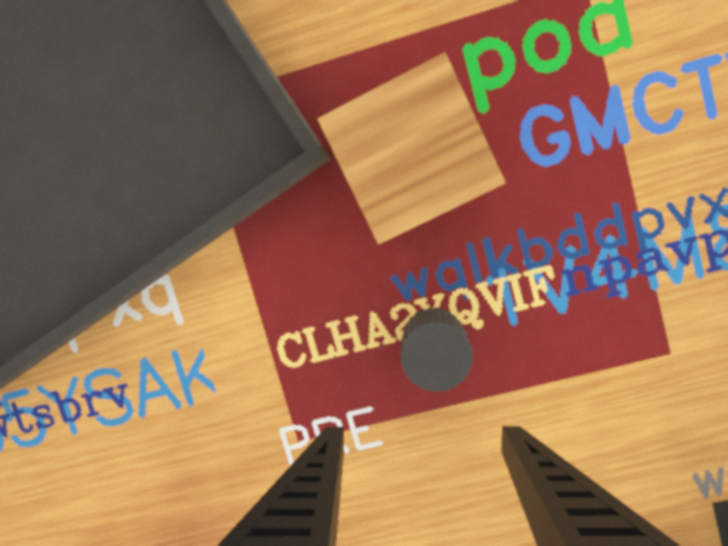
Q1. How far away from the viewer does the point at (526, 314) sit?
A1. Looks like 19.7 cm.

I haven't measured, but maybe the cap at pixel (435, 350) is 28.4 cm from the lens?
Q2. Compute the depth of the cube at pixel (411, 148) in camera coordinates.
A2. Looks like 15.6 cm.

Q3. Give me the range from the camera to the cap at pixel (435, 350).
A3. Approximately 17.7 cm.

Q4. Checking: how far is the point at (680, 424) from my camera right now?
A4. 19.7 cm, roughly.

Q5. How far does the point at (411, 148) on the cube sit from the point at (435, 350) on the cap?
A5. Estimated: 6.2 cm.

